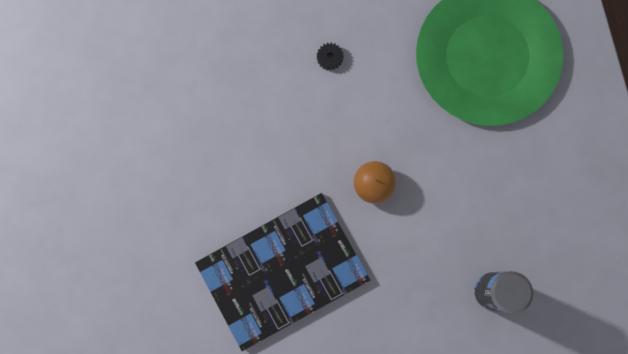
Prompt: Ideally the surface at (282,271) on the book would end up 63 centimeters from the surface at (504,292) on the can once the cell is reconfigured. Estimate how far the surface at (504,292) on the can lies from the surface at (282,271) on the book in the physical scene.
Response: 30.8 centimeters

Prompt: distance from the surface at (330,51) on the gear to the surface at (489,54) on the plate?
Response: 23 centimeters

